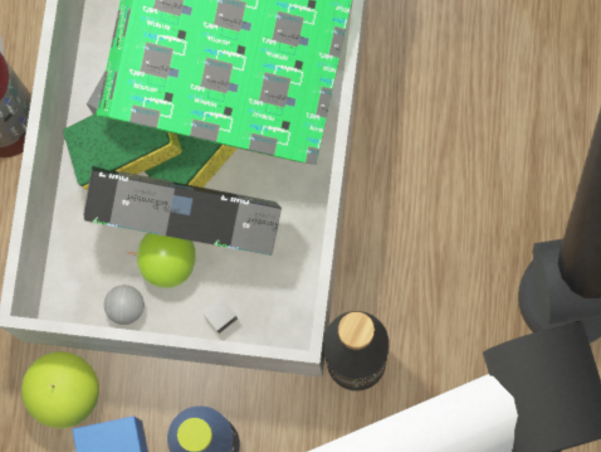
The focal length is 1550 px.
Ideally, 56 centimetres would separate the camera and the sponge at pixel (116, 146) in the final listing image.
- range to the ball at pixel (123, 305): 152 centimetres
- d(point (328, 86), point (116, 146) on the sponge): 21 centimetres
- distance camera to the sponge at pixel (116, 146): 148 centimetres
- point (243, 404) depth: 154 centimetres
